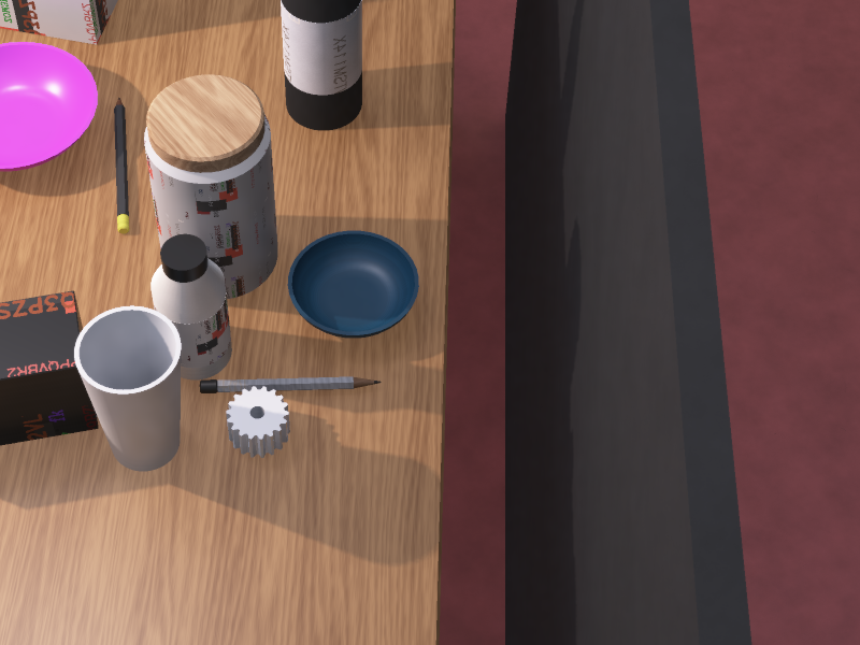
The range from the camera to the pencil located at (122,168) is 1.251 m.
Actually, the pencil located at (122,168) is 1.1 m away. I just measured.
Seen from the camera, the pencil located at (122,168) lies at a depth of 1.1 m.
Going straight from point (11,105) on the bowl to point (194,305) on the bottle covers 0.274 m.
